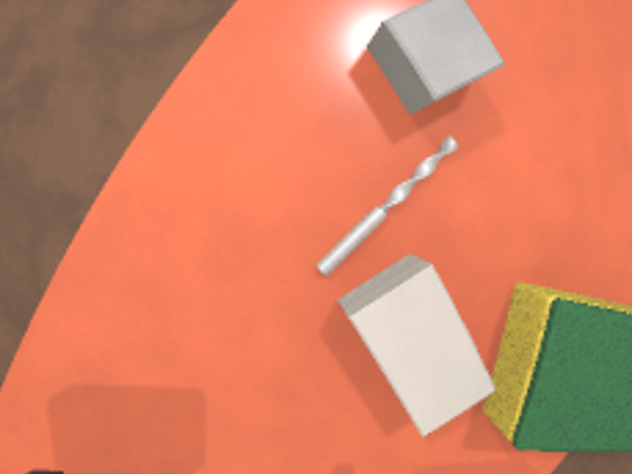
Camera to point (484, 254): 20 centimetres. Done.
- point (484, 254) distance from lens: 20 centimetres
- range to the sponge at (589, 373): 17 centimetres
